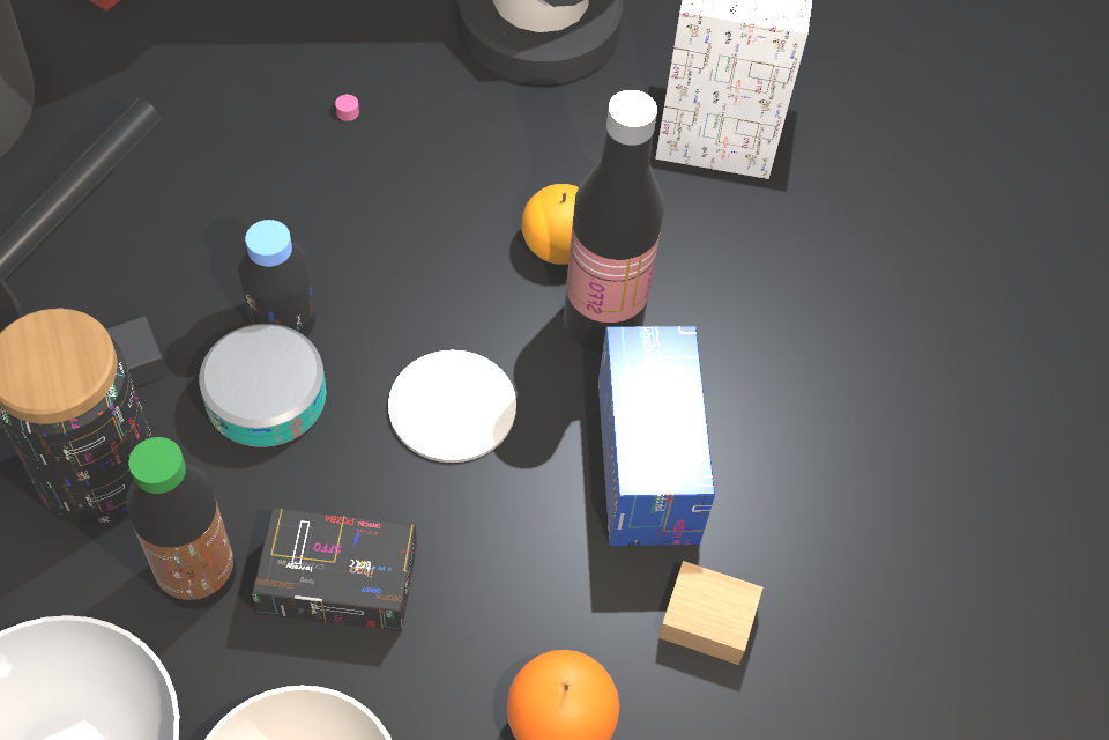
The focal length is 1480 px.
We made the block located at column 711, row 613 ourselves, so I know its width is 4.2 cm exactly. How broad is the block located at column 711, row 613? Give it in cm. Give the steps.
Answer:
Physical size = 4.2 cm, as given
Answer: 4.2 cm
